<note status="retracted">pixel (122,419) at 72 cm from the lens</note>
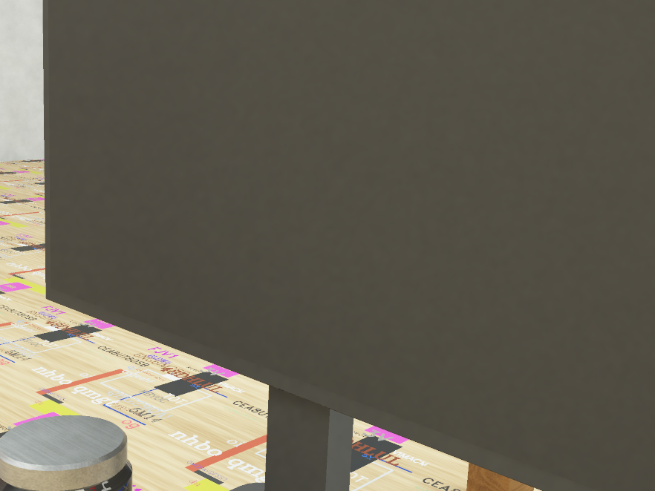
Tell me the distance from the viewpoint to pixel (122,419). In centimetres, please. 84.5
